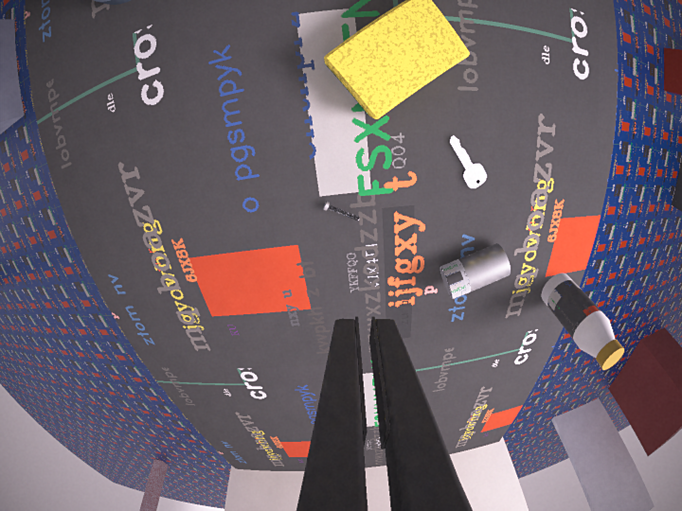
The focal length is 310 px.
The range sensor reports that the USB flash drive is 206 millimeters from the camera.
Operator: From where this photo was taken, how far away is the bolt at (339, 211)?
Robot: 247 millimeters.
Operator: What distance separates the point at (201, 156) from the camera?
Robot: 222 millimeters.
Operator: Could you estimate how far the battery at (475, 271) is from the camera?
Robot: 253 millimeters.
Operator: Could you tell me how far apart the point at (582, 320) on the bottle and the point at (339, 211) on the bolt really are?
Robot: 267 millimeters.
